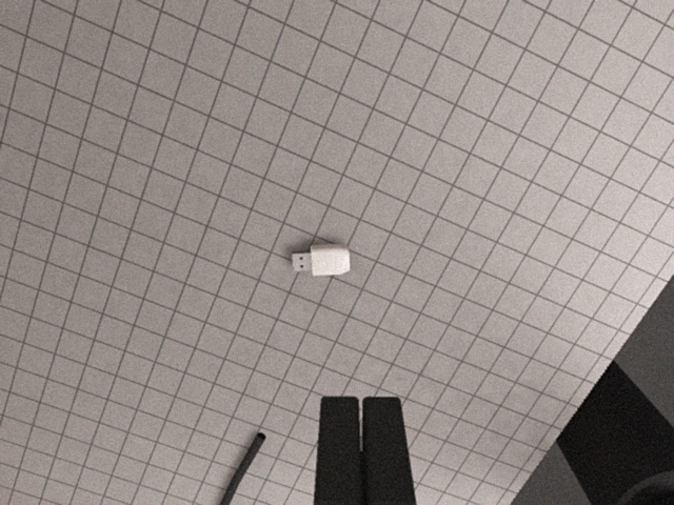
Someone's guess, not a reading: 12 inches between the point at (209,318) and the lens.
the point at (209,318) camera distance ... 14.5 inches.
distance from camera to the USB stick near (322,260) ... 13.5 inches.
